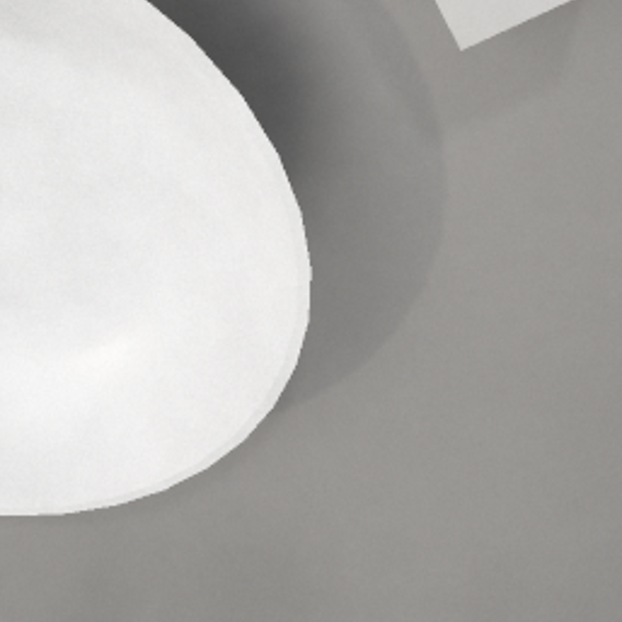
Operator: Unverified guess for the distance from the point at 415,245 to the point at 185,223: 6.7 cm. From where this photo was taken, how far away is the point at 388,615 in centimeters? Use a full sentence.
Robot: The point at 388,615 is at a depth of 37.3 cm.
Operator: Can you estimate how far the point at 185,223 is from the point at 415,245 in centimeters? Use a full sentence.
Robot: Taking depth into account, the point at 415,245 and the point at 185,223 are 6 cm apart.
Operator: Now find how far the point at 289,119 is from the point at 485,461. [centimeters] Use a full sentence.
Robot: As the crow flies, the point at 485,461 to the point at 289,119 is 13.2 cm.
